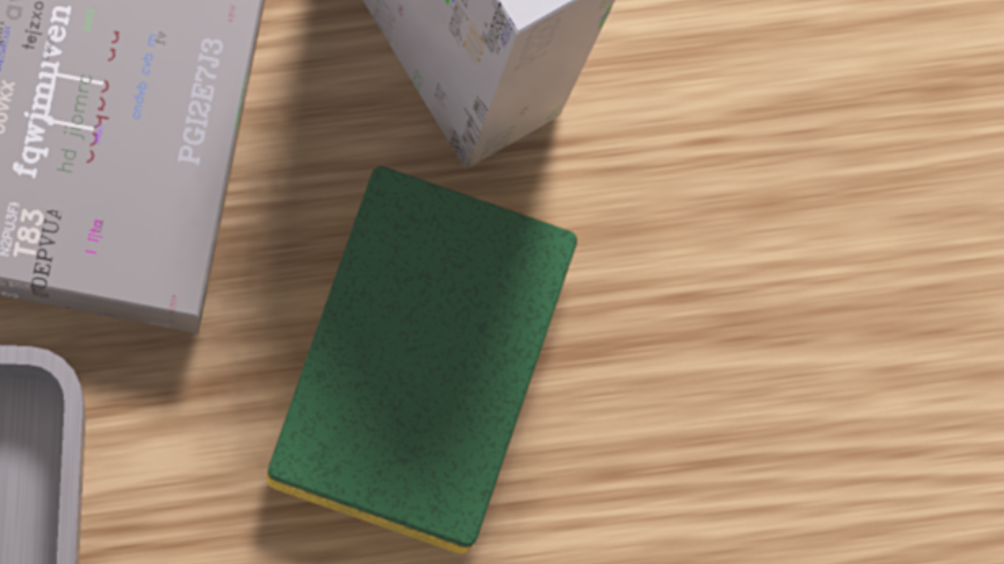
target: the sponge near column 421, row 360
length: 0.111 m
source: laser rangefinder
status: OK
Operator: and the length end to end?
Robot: The answer is 0.111 m.
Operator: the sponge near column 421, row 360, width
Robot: 0.07 m wide.
